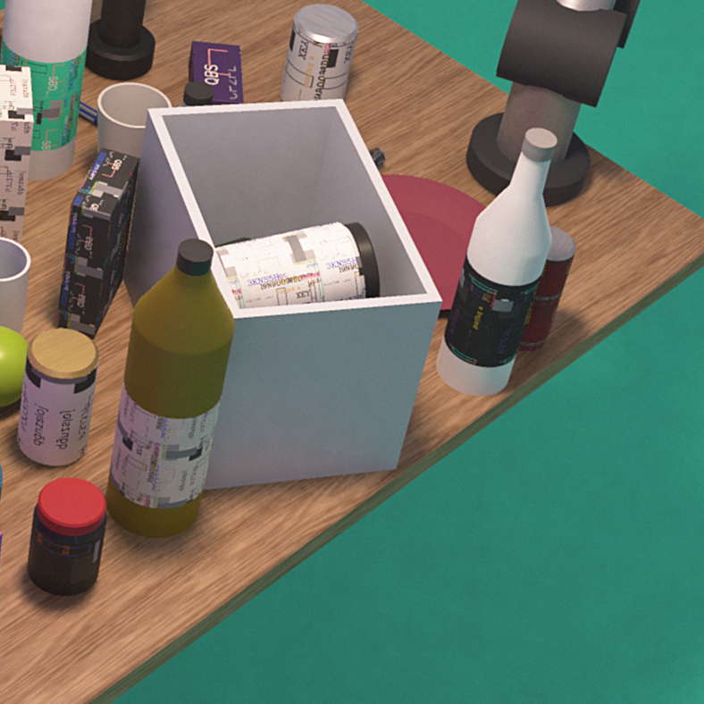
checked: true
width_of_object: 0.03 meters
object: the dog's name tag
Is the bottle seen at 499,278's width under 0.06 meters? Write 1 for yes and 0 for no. 0
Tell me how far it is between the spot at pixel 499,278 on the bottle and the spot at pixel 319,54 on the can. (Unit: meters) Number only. 0.46
